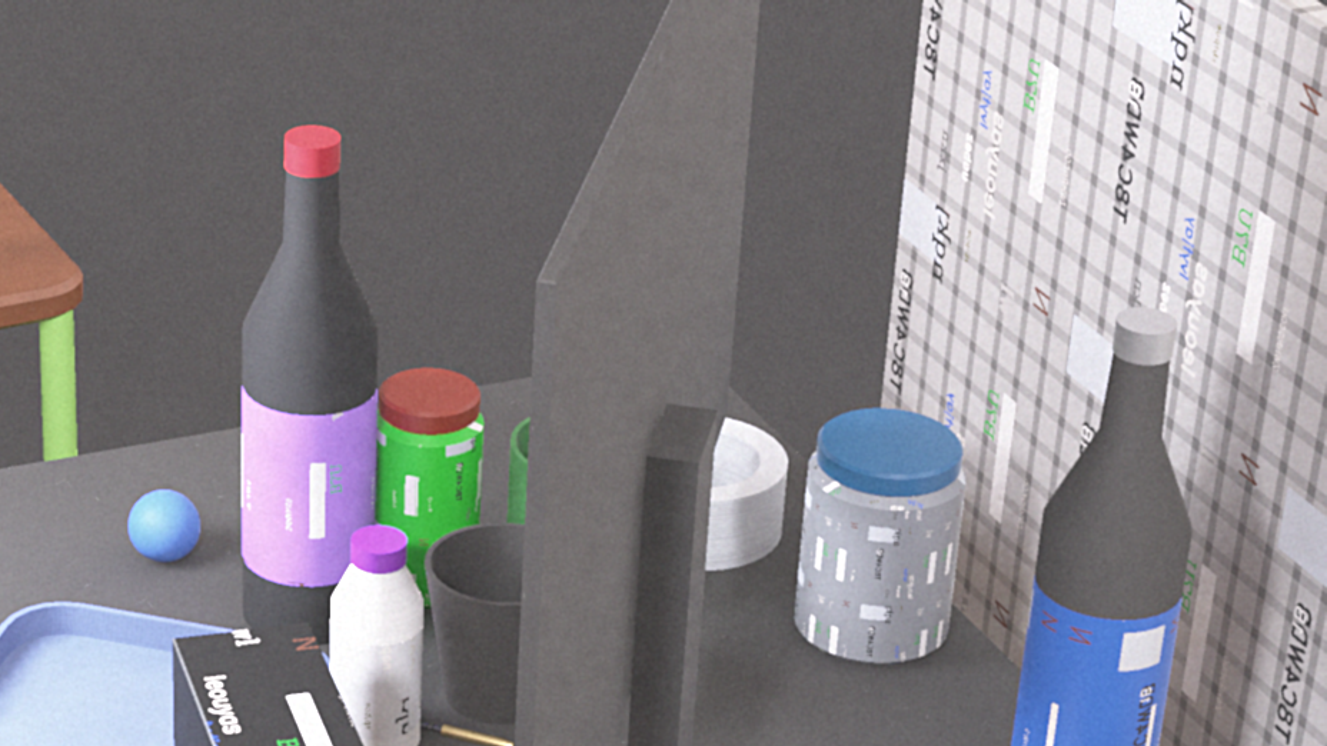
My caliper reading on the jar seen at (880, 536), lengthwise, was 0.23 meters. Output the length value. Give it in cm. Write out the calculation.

Actual span ≈ 23.0 cm (given)
No estimate is needed, so the answer is 23.0 cm.
